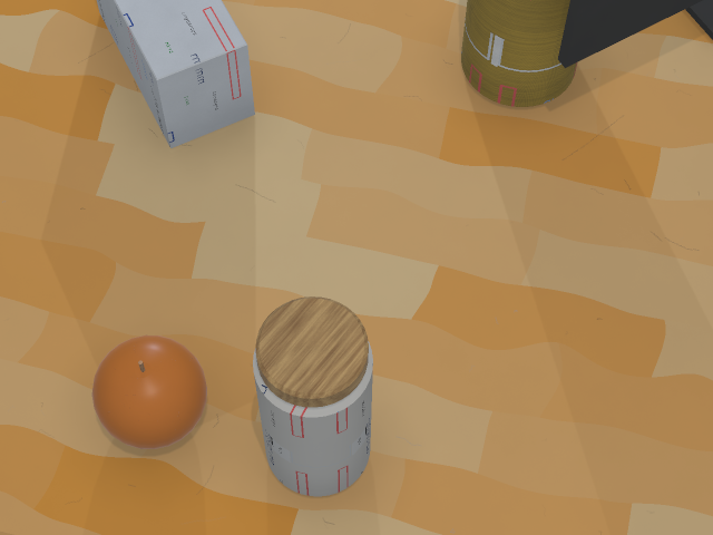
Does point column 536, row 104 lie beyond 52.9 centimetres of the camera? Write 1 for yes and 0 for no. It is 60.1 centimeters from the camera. 1
